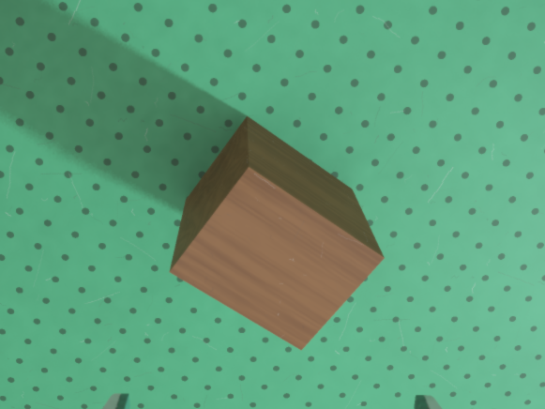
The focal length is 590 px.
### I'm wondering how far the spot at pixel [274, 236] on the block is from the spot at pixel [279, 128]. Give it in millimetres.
77

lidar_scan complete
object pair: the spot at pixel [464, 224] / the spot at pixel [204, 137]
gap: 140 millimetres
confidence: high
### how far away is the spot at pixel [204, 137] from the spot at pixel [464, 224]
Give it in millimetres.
140

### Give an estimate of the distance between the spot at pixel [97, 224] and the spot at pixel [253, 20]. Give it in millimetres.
127

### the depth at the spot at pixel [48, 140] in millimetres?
277

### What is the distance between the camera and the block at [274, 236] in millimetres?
223

